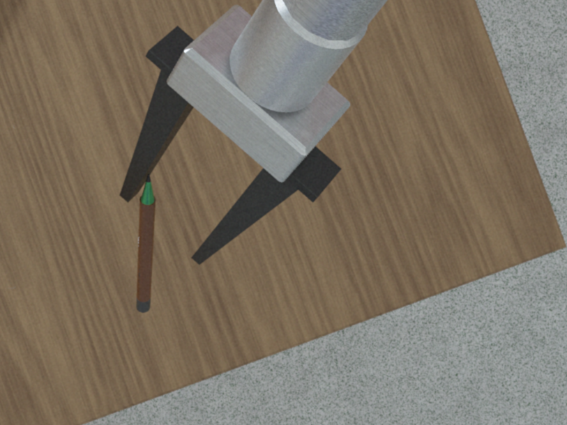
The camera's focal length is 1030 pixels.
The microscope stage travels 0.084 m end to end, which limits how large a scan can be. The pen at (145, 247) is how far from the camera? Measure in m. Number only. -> 0.62
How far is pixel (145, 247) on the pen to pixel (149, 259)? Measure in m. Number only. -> 0.013
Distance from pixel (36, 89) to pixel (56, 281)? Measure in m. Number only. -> 0.139
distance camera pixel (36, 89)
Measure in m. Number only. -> 0.74
